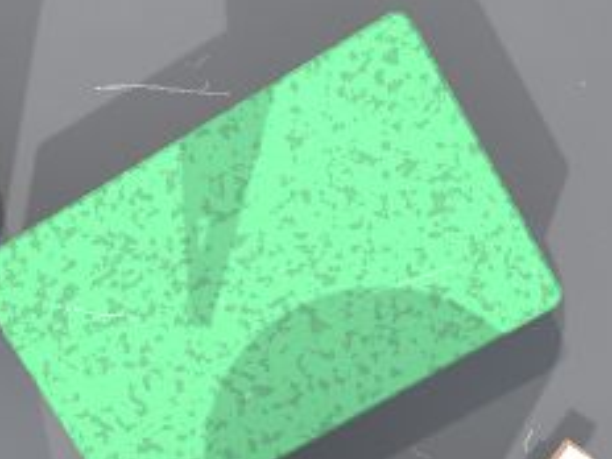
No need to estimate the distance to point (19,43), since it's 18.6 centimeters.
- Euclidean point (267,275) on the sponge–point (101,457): 4.6 centimeters
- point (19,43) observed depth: 18.6 centimeters
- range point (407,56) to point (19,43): 8 centimeters
